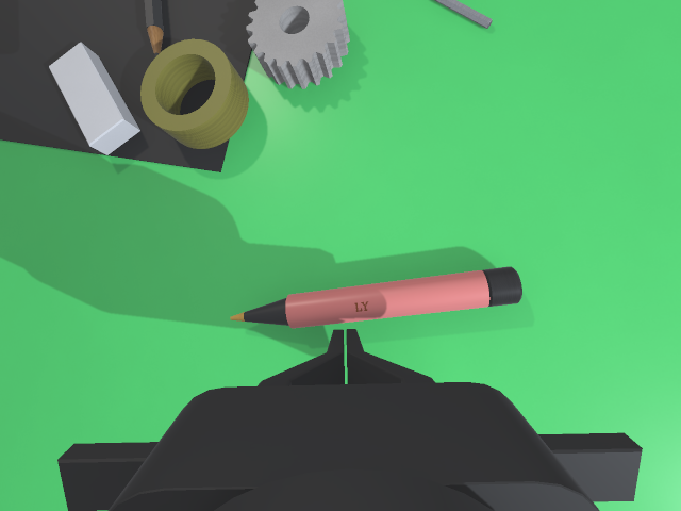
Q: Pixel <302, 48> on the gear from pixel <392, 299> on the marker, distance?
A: 12.4 cm
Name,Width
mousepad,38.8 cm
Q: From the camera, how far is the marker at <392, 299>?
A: 13.5 cm
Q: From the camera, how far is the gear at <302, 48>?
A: 15.7 cm
